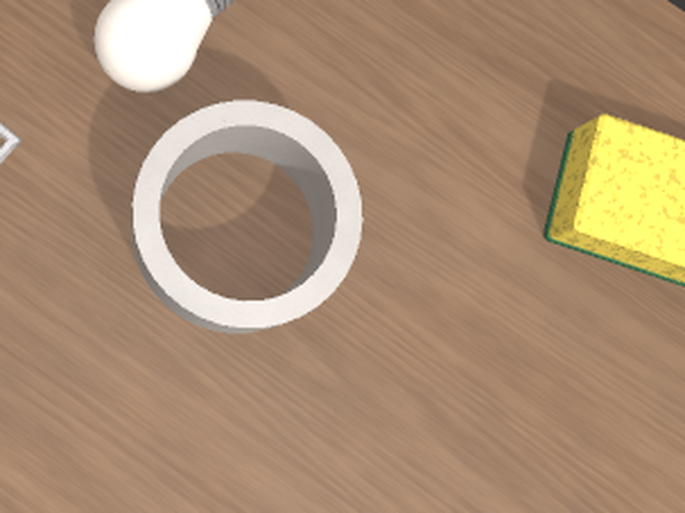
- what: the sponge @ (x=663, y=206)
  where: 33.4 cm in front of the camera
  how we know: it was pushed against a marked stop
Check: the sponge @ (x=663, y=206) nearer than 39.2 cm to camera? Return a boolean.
true
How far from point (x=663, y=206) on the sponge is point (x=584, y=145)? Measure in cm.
3.4
